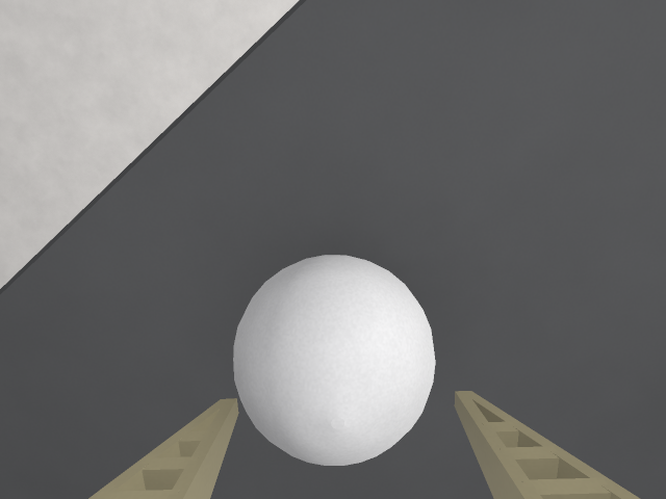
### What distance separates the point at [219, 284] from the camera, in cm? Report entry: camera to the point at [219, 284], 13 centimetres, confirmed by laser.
13

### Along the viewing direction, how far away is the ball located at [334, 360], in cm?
7.7

